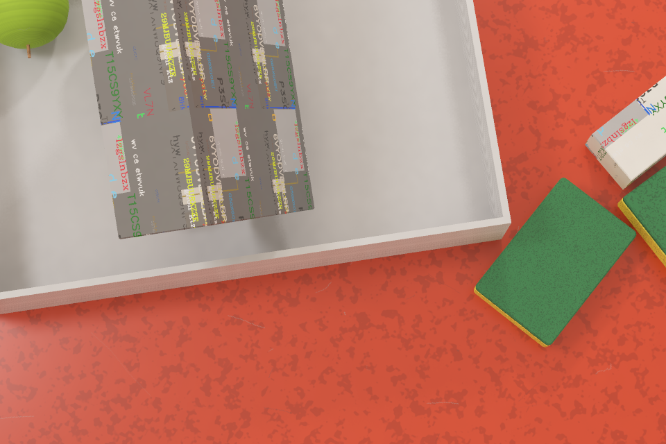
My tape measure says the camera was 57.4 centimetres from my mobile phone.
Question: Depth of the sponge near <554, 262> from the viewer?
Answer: 96.2 centimetres, roughly.

